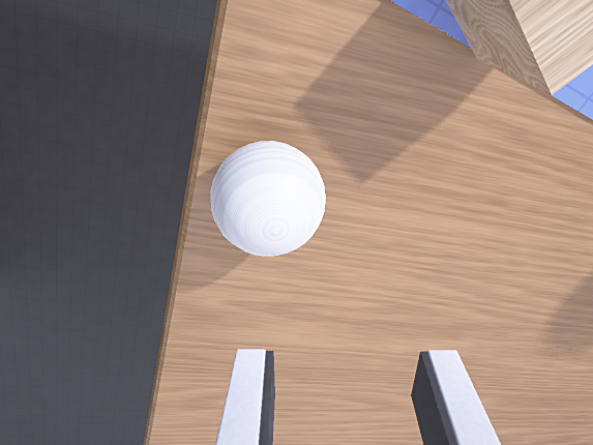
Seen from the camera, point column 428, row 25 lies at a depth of 17 centimeters.
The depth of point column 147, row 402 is 127 centimeters.
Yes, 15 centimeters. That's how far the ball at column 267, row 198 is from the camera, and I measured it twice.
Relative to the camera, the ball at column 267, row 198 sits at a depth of 15 centimeters.
